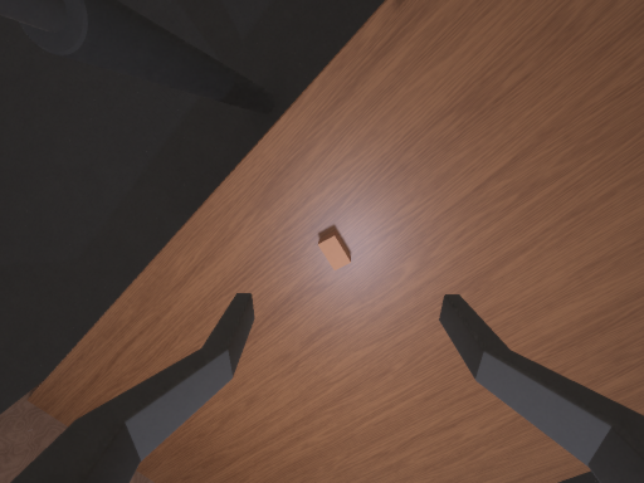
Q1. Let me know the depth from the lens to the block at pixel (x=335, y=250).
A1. 377 millimeters.

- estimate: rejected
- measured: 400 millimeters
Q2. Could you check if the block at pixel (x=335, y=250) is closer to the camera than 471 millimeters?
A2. Yes.

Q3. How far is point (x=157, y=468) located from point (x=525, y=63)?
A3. 1079 millimeters.

